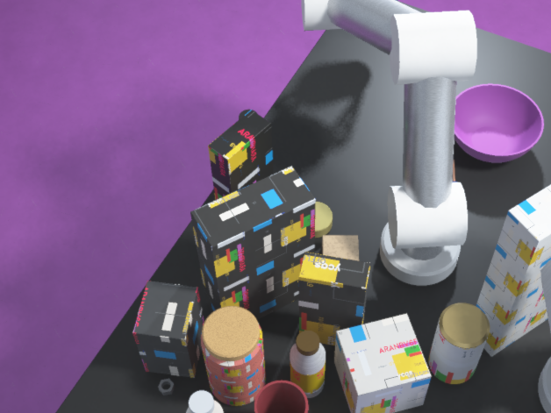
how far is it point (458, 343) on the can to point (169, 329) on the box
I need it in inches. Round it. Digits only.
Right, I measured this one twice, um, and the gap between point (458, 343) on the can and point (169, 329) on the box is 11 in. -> 11
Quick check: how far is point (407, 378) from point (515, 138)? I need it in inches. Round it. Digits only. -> 15
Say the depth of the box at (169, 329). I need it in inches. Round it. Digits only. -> 34
